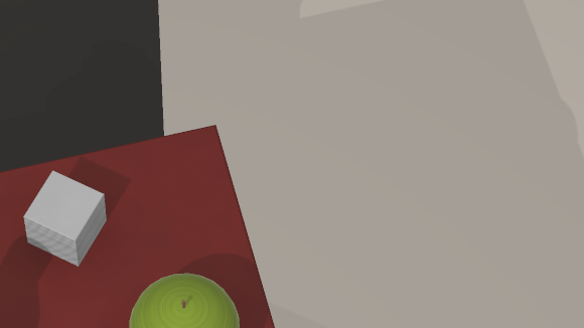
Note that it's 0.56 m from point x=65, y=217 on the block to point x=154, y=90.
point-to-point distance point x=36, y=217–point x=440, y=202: 1.03 m
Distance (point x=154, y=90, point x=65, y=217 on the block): 0.56 m
